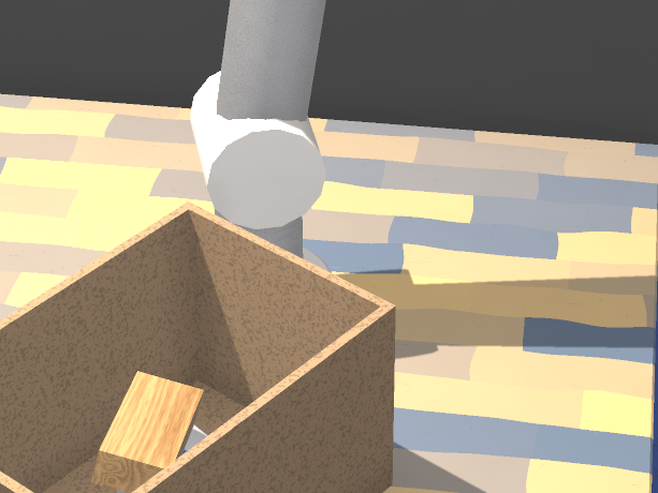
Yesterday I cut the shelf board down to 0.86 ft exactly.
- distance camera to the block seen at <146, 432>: 4.4 ft
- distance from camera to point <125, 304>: 4.8 ft
